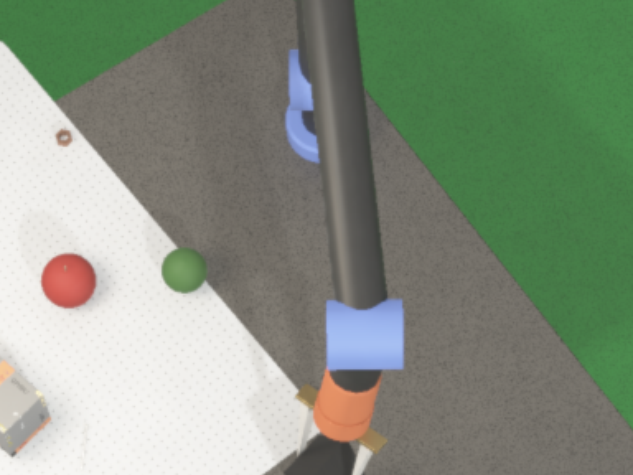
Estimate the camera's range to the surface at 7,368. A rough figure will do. Around 3 m
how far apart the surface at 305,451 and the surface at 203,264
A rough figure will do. Around 0.3 m
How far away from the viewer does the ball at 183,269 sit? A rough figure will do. Around 3 m
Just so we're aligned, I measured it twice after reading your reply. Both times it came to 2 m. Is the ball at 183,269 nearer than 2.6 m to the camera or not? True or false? True
